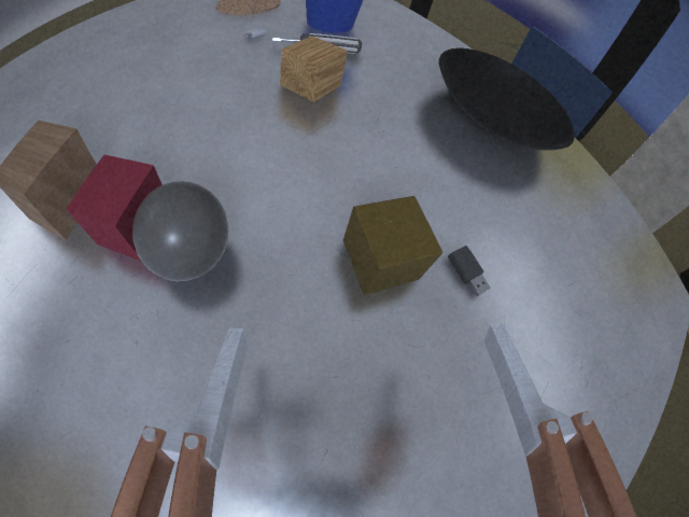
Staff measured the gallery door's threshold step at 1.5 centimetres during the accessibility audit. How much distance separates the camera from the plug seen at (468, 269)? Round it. Roughly 21 centimetres.
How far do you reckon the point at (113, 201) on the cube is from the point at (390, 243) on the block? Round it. Roughly 16 centimetres.
